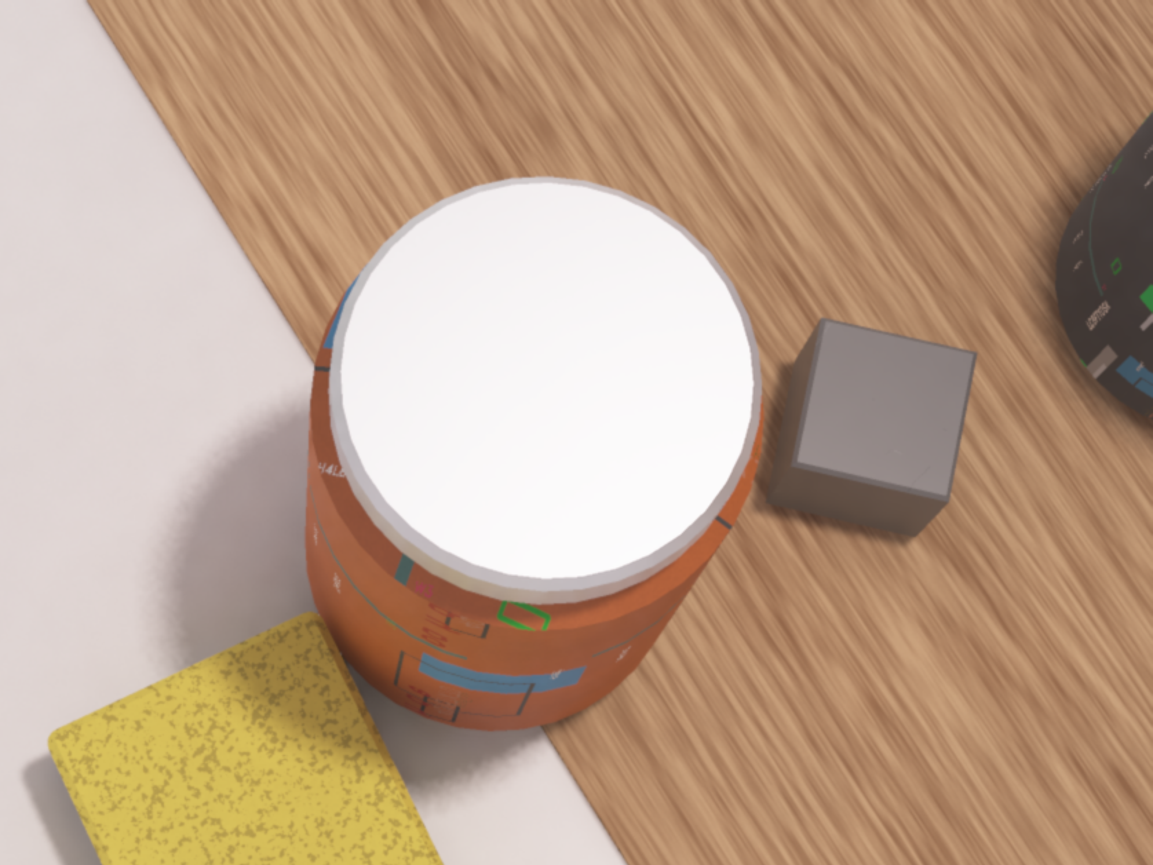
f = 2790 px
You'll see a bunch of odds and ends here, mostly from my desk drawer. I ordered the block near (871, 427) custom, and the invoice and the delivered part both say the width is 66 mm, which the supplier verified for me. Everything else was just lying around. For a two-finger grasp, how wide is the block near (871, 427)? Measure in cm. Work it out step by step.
Real size = 6.6 cm, as given
There's nothing to calculate: the width is 6.6 cm.
